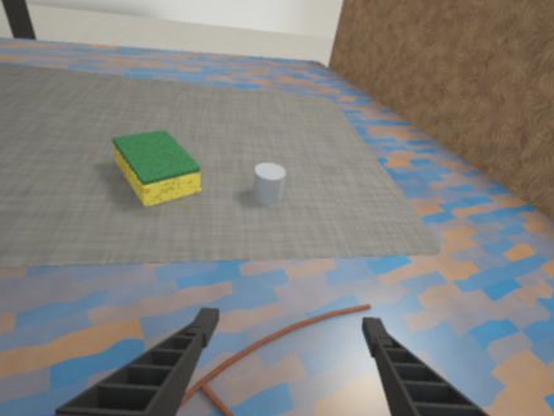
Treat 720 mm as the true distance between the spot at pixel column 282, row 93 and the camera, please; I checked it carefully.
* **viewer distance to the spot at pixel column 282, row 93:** 720 mm.
